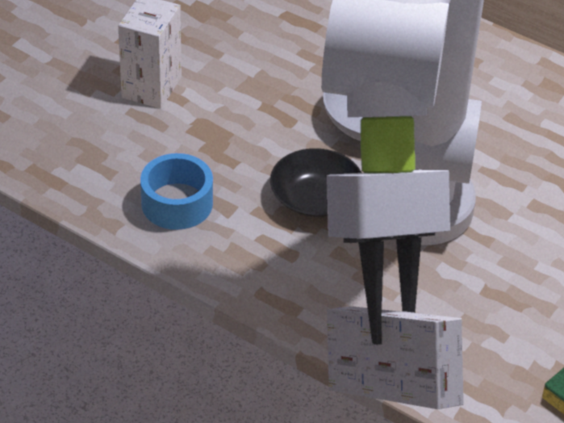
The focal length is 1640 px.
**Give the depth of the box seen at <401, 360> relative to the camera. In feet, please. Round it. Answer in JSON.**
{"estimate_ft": 5}

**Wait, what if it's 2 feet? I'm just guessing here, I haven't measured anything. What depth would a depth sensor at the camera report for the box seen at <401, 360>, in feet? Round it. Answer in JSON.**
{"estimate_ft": 5}

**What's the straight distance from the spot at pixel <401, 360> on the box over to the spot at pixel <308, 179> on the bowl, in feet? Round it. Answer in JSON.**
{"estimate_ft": 2}

